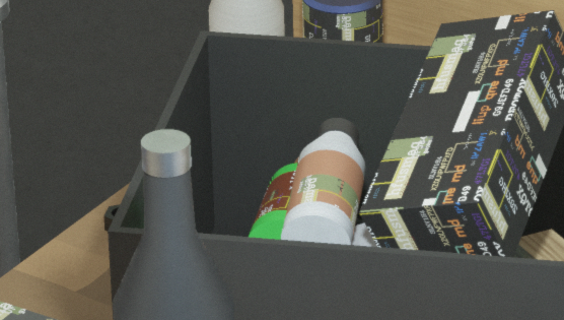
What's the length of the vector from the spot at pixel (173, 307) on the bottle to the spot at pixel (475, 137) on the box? around 0.3 m
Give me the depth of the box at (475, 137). around 1.92 m
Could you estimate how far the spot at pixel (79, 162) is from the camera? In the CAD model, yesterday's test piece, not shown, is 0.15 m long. around 3.89 m
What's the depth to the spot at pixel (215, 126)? around 2.16 m
